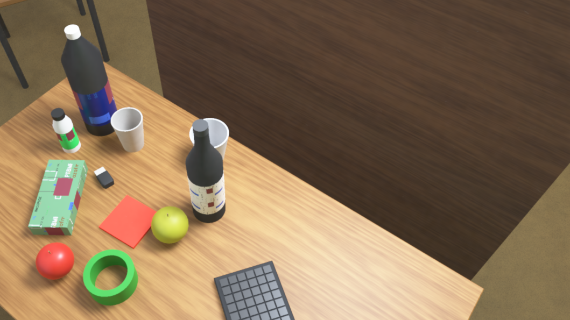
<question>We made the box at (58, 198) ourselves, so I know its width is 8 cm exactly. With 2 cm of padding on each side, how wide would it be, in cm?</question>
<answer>12 cm.</answer>
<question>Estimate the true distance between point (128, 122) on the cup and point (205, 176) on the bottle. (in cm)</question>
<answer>30 cm.</answer>
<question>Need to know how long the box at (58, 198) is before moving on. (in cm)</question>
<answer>15 cm.</answer>
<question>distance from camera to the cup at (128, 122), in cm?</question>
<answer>109 cm.</answer>
